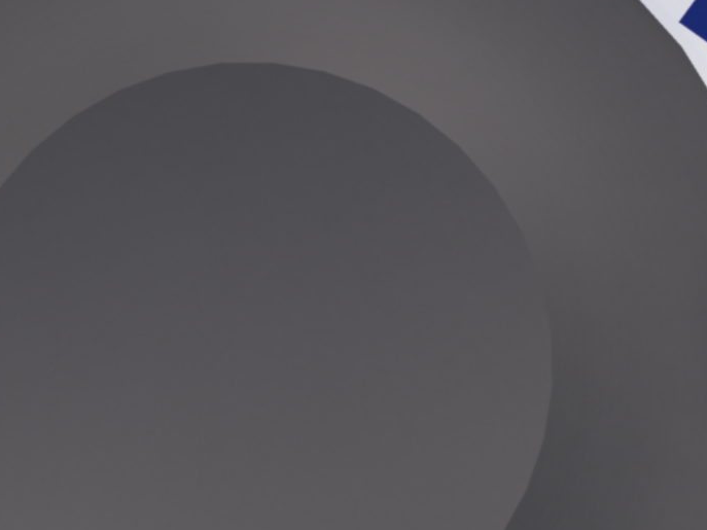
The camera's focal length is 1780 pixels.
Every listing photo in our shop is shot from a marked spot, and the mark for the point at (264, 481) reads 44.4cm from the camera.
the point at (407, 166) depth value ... 45.5cm
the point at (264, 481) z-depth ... 44.4cm
